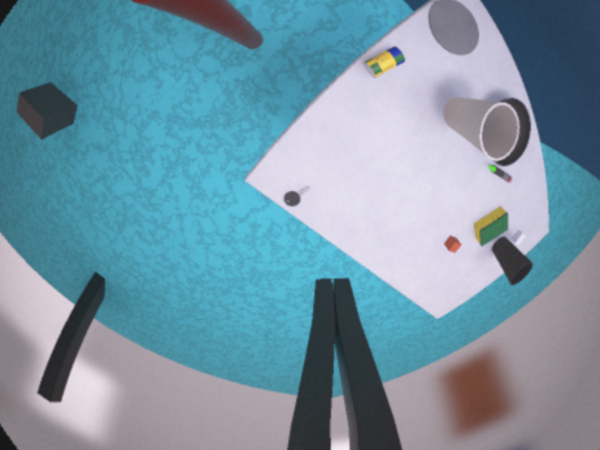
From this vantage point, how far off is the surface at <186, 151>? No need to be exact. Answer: 108 cm
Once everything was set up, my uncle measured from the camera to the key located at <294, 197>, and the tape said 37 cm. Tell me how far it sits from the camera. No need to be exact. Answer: 37 cm
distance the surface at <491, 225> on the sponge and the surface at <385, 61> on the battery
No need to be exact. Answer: 40 cm
